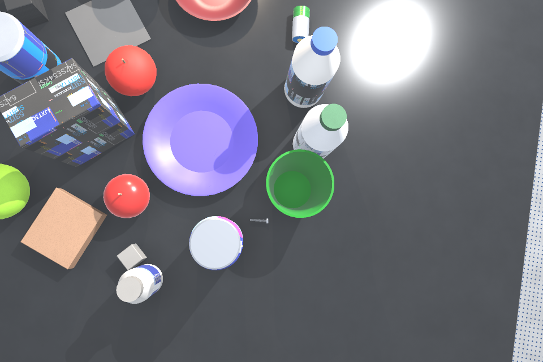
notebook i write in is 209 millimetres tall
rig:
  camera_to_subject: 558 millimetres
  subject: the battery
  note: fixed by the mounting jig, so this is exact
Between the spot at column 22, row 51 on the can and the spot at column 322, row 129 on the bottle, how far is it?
About 334 millimetres
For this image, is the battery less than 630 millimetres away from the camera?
Yes
